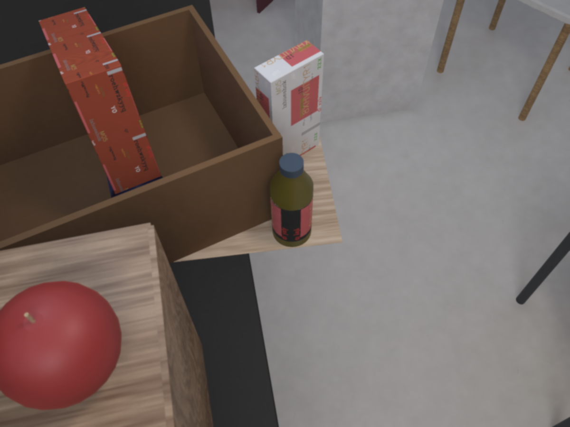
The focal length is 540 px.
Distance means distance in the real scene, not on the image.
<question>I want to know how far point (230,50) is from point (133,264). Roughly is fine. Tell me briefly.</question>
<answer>2.01 m</answer>
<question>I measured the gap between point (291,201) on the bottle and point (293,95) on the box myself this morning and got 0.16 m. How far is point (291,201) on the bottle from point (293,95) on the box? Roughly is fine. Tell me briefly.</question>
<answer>Based on your figure, 0.16 m.</answer>
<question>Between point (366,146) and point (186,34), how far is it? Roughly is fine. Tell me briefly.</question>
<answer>1.23 m</answer>
